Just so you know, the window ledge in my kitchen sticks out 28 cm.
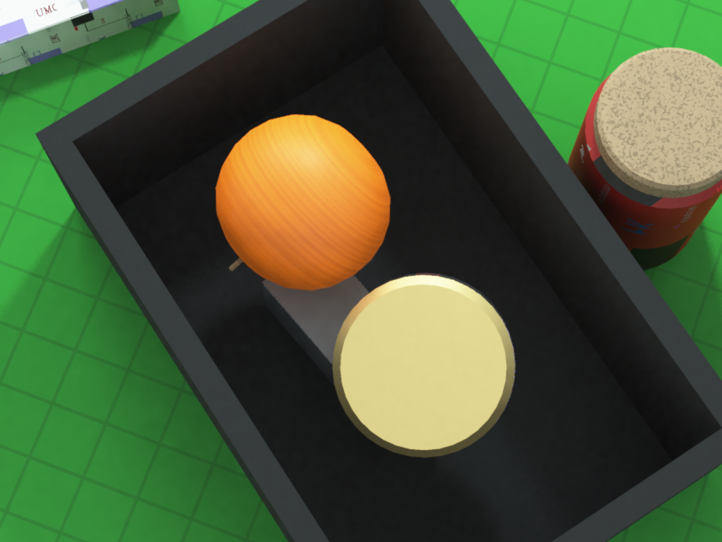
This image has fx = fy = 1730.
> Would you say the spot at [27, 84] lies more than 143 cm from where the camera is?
Nope
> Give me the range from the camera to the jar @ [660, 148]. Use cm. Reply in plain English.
That's 78.5 cm.
